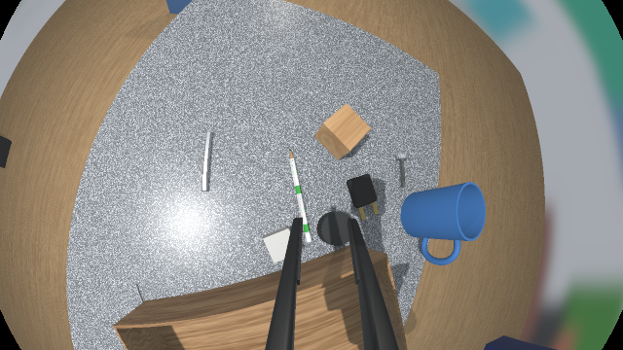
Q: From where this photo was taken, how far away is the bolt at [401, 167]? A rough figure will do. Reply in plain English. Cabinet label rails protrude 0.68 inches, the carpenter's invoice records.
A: Seen from the camera, the bolt at [401, 167] lies at a depth of 12 inches.
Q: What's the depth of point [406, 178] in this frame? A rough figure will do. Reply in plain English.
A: Measured from the camera, point [406, 178] is 13 inches away.
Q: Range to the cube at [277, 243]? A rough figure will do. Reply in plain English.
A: The scene depth at the cube at [277, 243] is 9 inches.
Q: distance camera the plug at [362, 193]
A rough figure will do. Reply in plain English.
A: The camera is separated from the plug at [362, 193] by 11 inches.
